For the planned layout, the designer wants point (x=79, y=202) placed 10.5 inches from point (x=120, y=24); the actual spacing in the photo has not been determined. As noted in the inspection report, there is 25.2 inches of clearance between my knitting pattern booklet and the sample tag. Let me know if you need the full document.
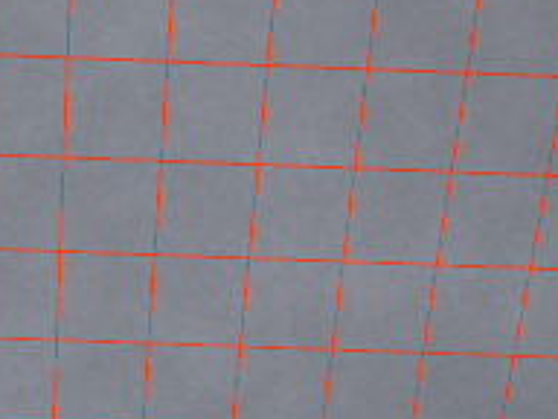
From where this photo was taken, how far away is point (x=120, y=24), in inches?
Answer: 5.8
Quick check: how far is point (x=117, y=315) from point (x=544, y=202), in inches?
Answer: 3
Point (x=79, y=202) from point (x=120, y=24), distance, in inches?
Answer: 1.2
